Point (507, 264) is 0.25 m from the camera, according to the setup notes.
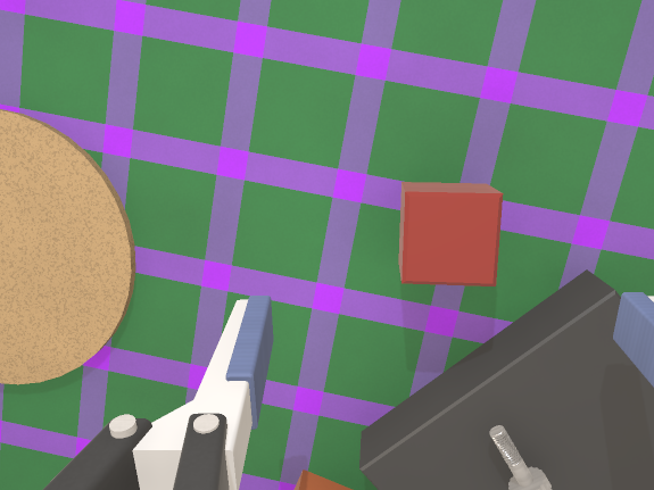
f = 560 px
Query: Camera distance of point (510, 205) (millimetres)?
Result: about 244 mm
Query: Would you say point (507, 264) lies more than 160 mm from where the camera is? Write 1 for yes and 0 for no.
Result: 1
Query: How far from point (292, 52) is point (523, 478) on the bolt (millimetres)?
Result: about 199 mm
